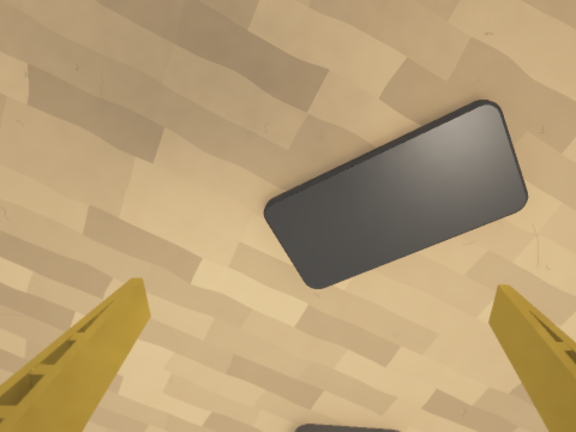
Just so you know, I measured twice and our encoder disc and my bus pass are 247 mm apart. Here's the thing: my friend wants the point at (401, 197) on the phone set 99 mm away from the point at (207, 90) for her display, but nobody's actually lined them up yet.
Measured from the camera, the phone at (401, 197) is 204 mm away.
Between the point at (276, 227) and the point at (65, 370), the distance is 149 mm.
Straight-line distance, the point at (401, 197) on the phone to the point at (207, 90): 122 mm.
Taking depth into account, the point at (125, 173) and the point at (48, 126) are 48 mm apart.
